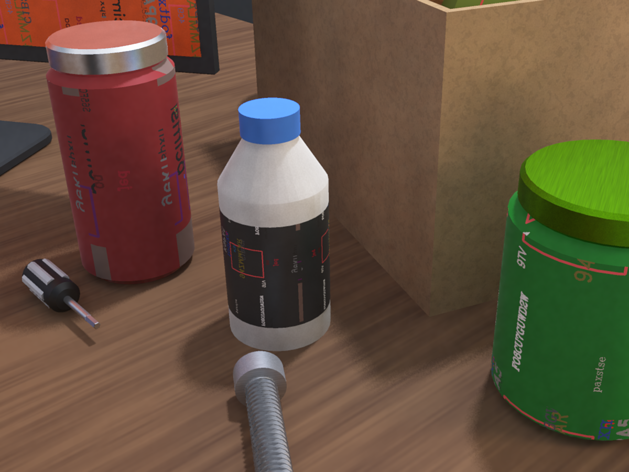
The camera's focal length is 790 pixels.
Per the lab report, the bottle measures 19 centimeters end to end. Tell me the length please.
19 centimeters

